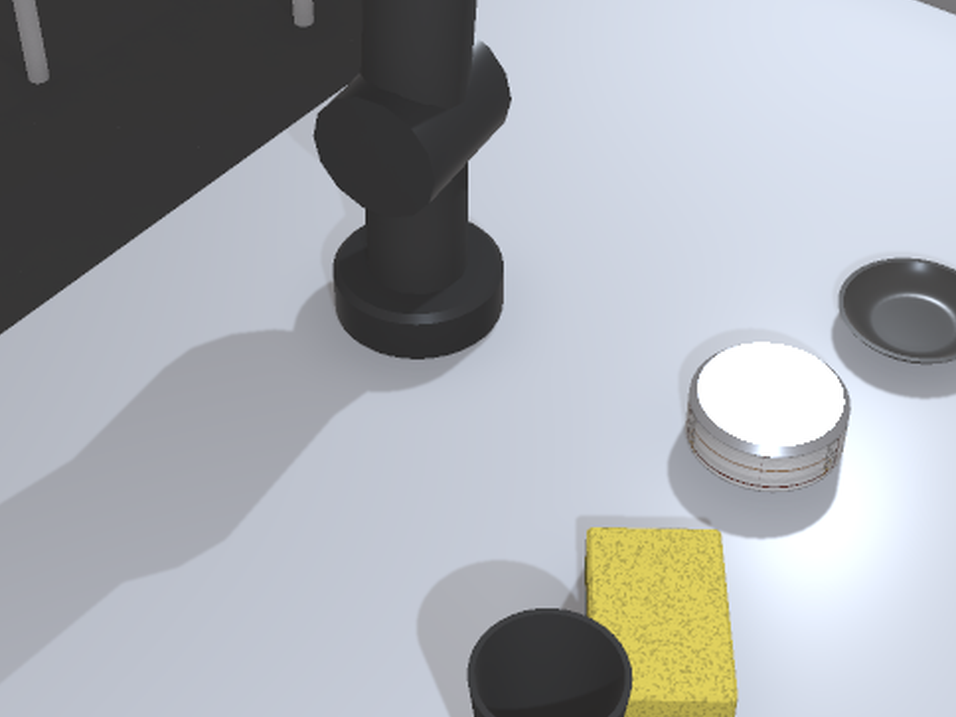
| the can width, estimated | 3.2 inches. |
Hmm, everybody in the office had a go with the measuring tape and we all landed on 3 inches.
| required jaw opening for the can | 3 inches. |
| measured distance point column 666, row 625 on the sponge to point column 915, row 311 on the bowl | 10.8 inches. |
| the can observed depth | 35.2 inches. |
